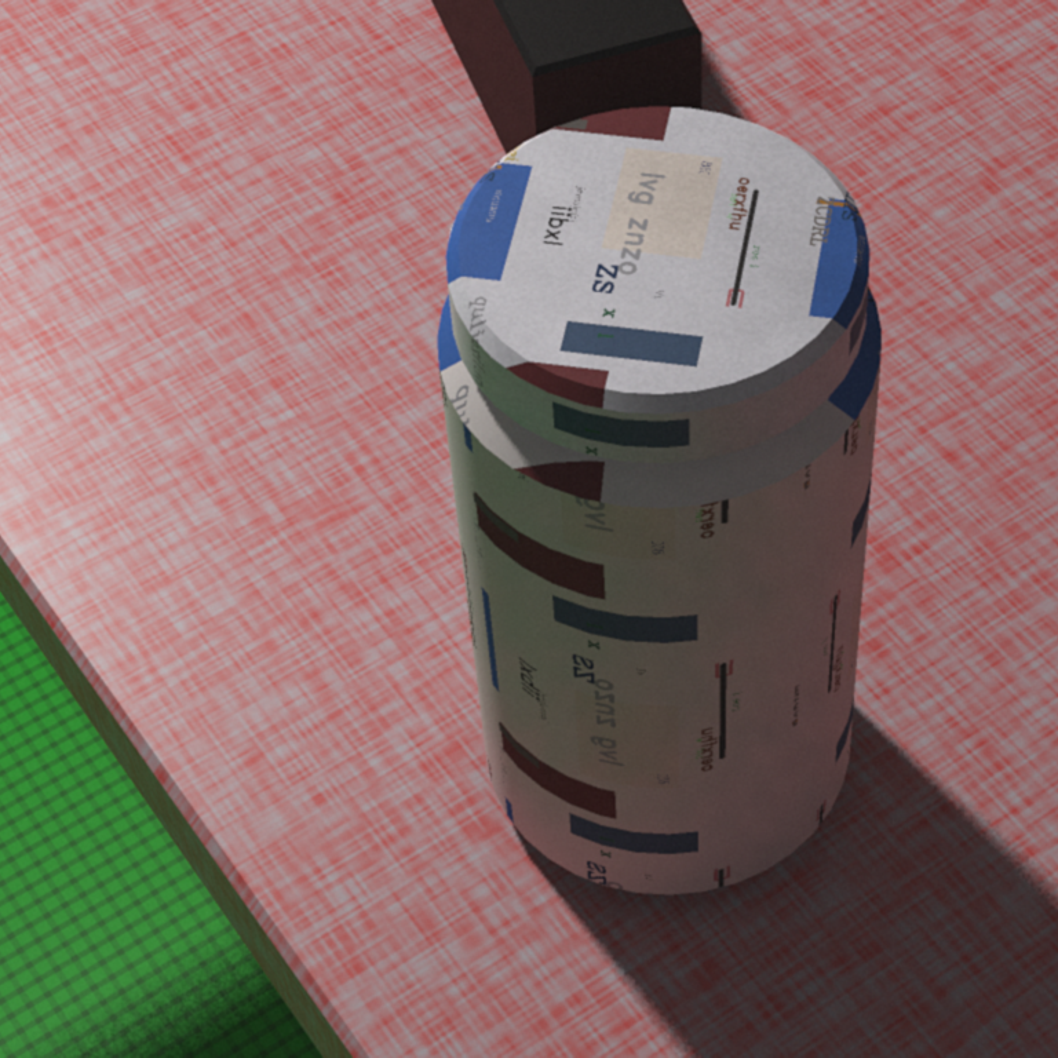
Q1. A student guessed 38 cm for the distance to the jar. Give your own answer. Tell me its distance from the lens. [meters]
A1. 0.381 meters

